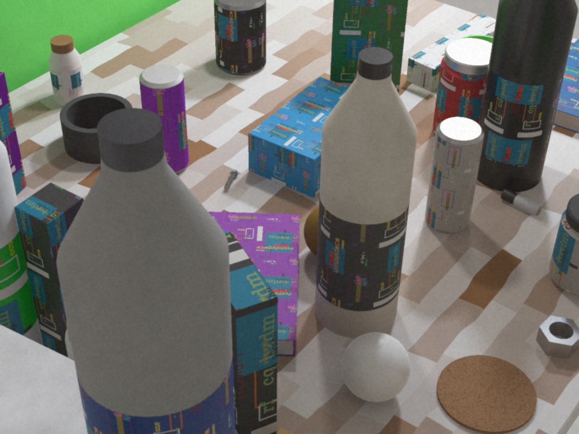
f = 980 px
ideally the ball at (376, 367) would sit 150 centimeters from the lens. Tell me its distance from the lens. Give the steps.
Physical span ≈ 6.4 cm
Opposite edges: (341, 367), (409, 367)
Span in pixels = 409 - 341 = 68 px
Distance from the camera = focal length · physical span / span in pixels = 980 · 6.4 / 68 = 92.2 cm
